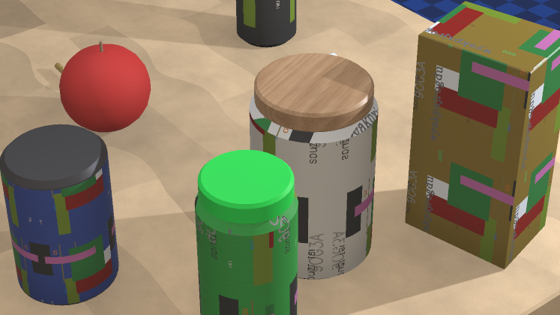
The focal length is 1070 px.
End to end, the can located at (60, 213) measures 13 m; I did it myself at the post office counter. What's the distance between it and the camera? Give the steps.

13 m can't be right, so I'll go by the picture.
Real size: about 12.6 cm
Edge pixels: (48, 125), (76, 303)
Size in the image = sqrt((76 - 48)^2 + (303 - 125)^2) = 180 px
Depth = focal length * real size / size in the image = 1070 * 12.6 / 180 = 74.9 cm
